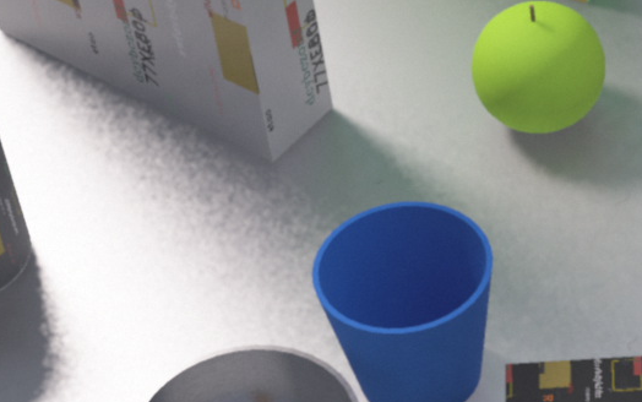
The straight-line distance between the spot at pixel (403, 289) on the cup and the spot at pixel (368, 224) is 0.05 m.
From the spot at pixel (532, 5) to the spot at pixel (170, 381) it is 0.28 m.
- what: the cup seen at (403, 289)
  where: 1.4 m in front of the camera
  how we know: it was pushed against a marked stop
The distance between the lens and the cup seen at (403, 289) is 1.4 m.
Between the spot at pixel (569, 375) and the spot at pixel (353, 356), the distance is 0.11 m.
